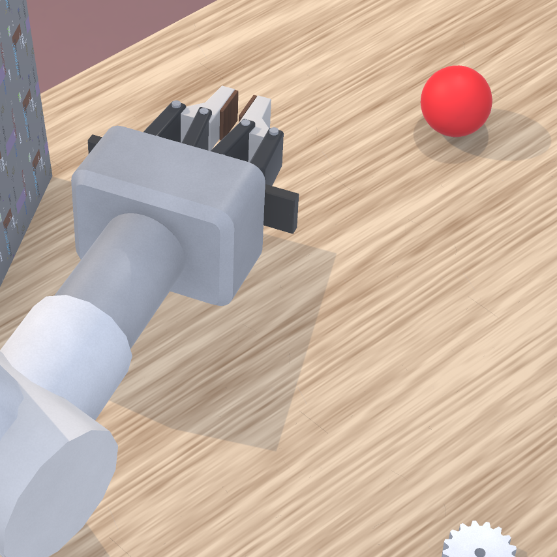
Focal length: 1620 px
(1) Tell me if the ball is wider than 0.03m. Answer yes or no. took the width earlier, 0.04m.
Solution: Yes.
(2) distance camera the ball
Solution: 0.91m.
